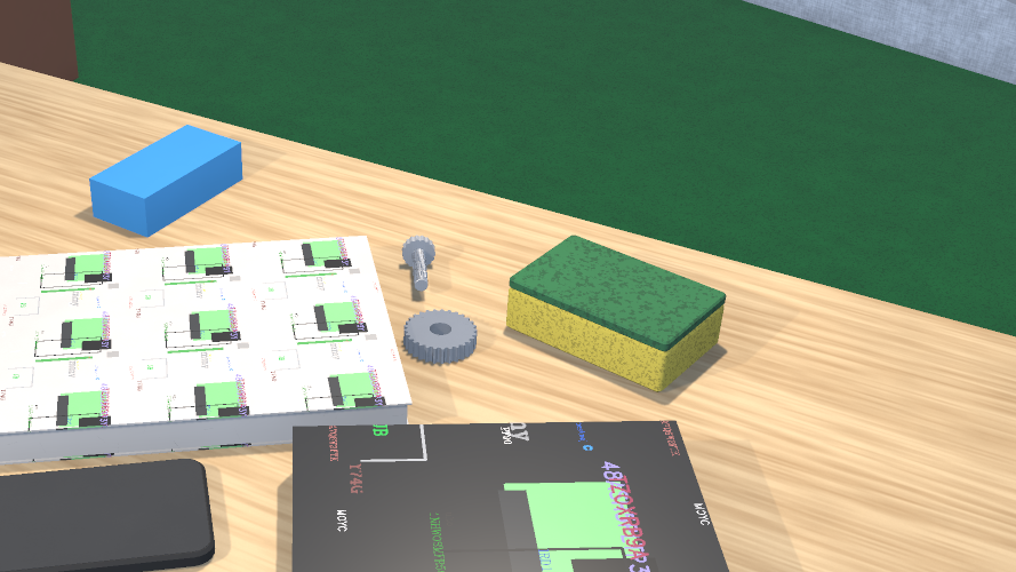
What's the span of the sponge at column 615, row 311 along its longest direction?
11 cm

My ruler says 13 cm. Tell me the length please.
13 cm

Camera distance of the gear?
93 cm

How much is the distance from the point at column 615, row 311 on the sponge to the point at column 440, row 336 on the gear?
11 cm

